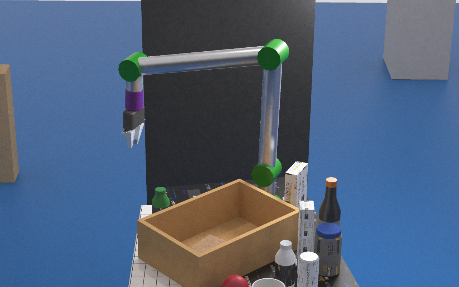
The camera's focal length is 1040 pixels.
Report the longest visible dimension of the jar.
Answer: 0.15 m.
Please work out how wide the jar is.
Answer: 0.07 m.
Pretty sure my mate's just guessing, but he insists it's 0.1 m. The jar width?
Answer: 0.07 m.
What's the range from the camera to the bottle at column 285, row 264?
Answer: 2.69 m.
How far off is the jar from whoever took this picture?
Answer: 2.75 m.
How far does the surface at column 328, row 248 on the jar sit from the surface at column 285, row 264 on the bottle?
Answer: 0.14 m.
